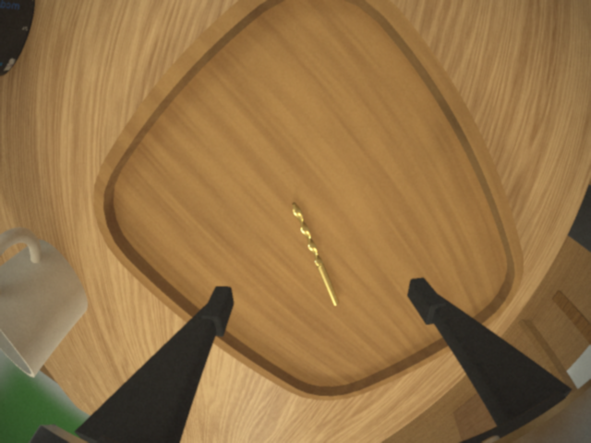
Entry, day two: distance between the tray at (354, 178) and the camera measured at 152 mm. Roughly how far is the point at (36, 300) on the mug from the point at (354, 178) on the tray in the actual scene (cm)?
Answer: 29 centimetres.
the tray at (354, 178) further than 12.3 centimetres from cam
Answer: Yes.
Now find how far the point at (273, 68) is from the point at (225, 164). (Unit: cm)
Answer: 6.3 centimetres.
